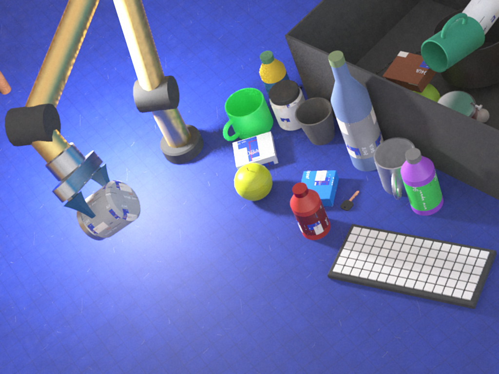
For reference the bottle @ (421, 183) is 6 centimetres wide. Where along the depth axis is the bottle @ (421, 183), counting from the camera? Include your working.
Real size = 6.0 cm (your figure)
Opposite edges: (405, 186), (436, 176)
Apparent size = √((436 - 405)² + (186 - 176)²) = 33 px
Focal length ≈ 1180 px
Distance from the camera = focal length × real size / apparent size = 1180 × 6.0 / 33 = 214.5 cm
